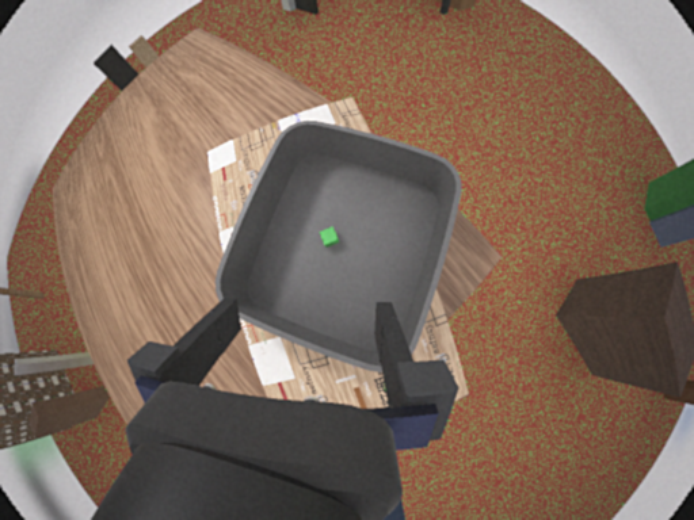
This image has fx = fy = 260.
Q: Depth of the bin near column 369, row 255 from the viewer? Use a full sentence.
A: Seen from the camera, the bin near column 369, row 255 lies at a depth of 329 mm.
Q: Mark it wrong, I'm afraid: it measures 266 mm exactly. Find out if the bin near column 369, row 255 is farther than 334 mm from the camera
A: no
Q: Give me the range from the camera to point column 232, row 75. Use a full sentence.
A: Point column 232, row 75 sits 330 mm from the camera.
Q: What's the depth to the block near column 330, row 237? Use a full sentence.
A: The block near column 330, row 237 is at a depth of 256 mm.
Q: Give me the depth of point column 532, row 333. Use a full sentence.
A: The camera sees point column 532, row 333 at a depth of 919 mm.
